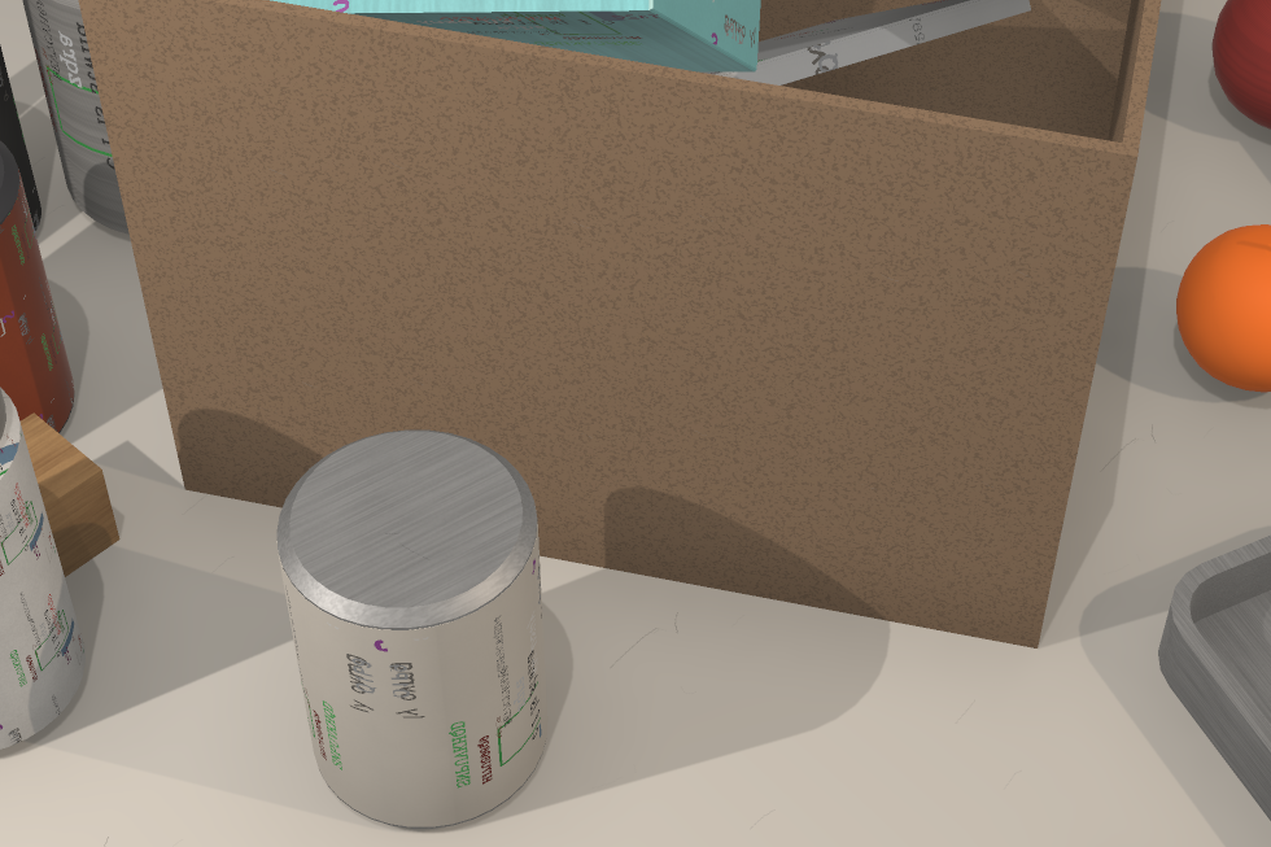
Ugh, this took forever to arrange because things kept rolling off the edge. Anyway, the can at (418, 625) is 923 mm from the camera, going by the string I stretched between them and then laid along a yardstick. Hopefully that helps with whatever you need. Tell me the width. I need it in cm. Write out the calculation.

Depth = 92.3 cm (from the question)
Edges: (296, 649), (541, 608)
Span in the image = √((541 − 296)² + (649 − 608)²) = 248 px
Focal length ≈ 2350 px
Physical span = depth × span in the image / focal length = 92.3 × 248 / 2350 = 9.7 cm
